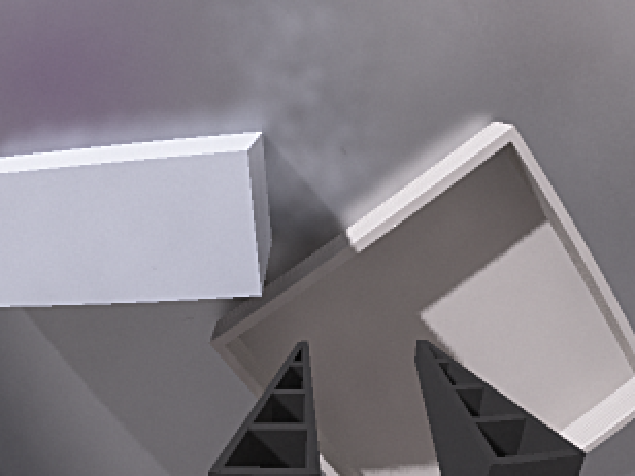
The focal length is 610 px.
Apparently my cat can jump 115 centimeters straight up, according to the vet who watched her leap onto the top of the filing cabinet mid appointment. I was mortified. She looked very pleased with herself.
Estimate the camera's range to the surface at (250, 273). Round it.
approximately 16 centimeters
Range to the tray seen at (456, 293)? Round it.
approximately 22 centimeters
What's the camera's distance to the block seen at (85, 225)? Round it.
approximately 15 centimeters
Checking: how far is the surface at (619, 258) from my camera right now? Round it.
approximately 22 centimeters
